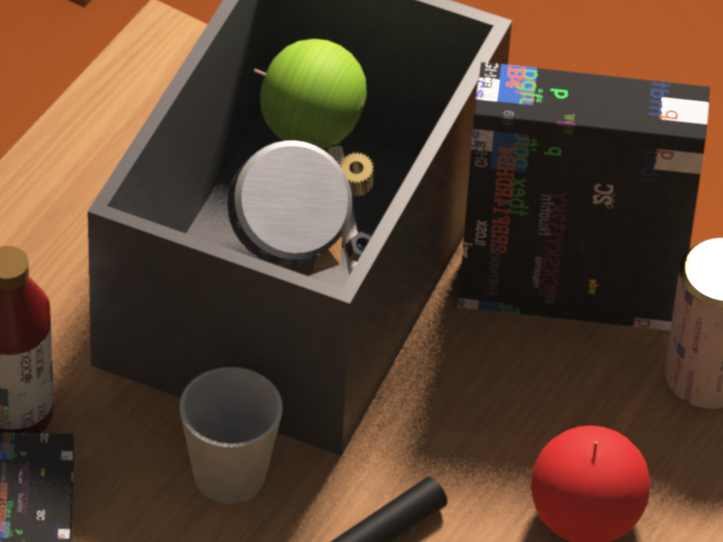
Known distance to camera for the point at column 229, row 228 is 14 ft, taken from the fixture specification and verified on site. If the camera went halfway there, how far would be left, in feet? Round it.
It works out to 7 ft.

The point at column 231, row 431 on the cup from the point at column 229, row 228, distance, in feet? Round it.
1 ft

